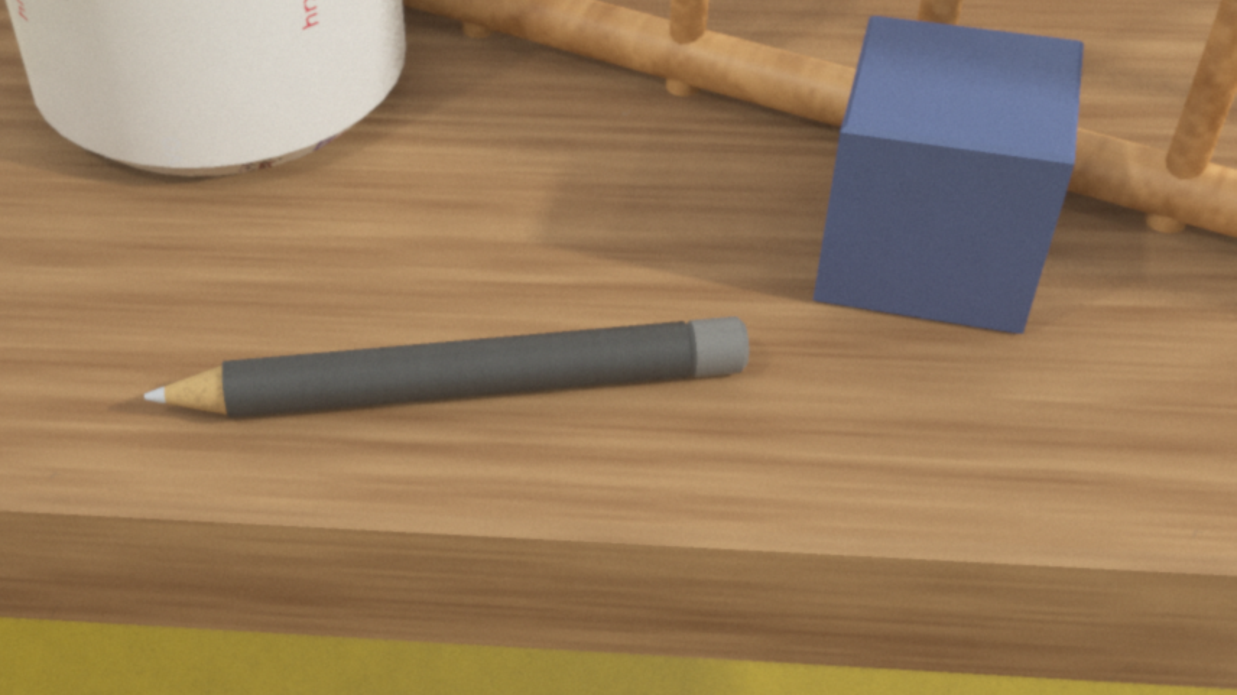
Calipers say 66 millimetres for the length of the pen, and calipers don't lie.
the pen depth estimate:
167 millimetres.
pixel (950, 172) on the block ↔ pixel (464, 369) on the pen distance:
55 millimetres.
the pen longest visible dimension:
66 millimetres.
